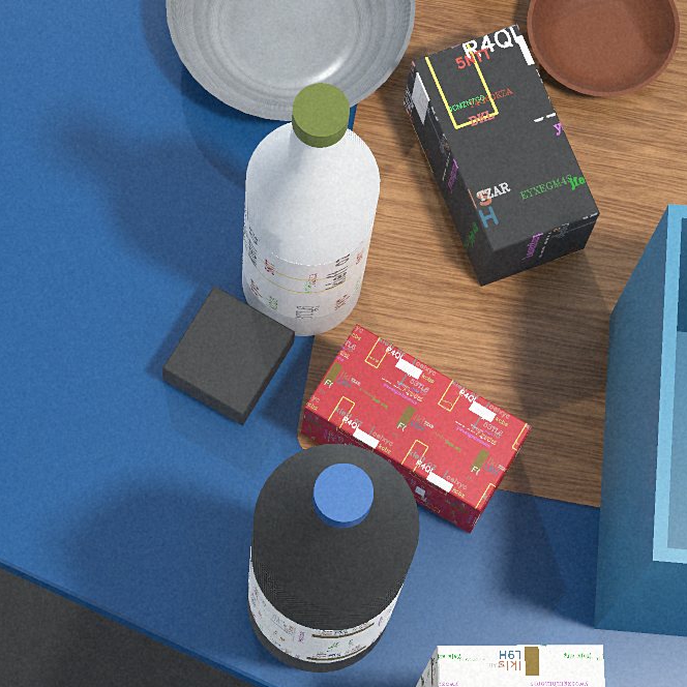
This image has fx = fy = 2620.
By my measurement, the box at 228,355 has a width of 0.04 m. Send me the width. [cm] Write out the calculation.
Actual size = 4.0 cm (your figure)
No estimate is needed, so the answer is 4.0 cm.
